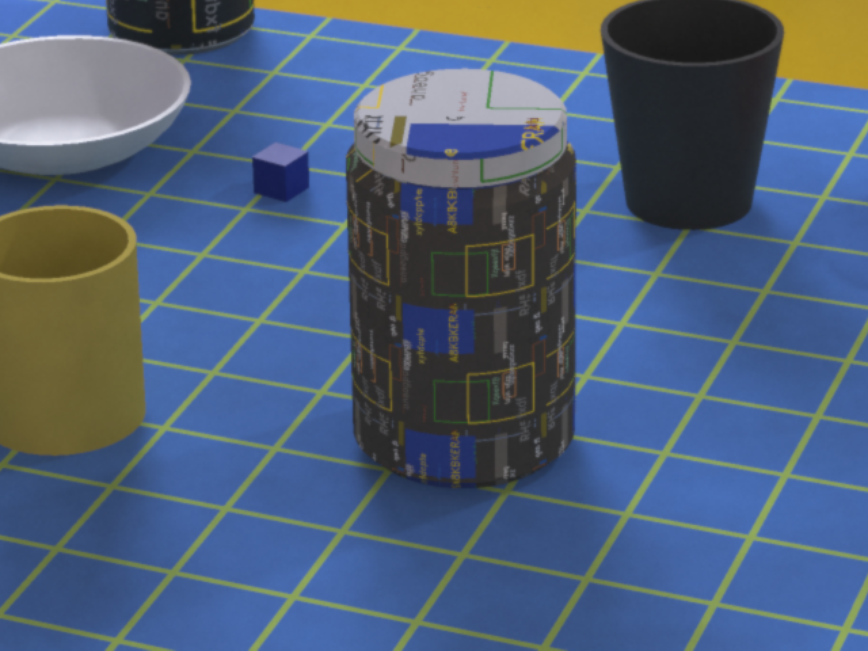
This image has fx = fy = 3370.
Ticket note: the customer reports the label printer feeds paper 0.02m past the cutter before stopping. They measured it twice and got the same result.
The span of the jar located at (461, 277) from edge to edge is 0.08m.
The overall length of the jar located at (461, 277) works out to 0.16m.
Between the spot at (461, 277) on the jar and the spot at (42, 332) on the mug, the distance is 0.17m.
